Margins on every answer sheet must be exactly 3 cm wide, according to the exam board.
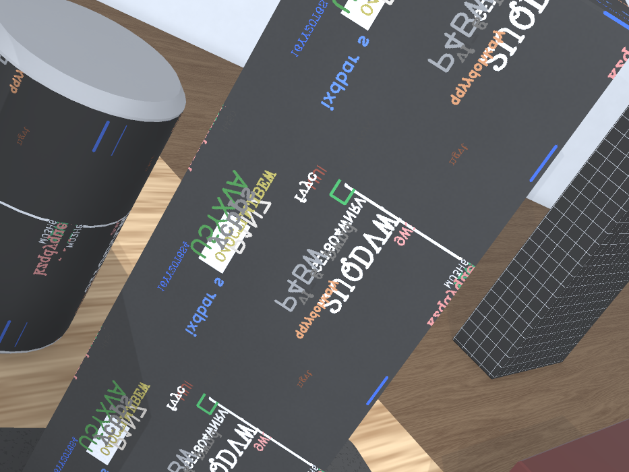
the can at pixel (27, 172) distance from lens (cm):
31.3
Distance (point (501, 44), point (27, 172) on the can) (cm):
16.2
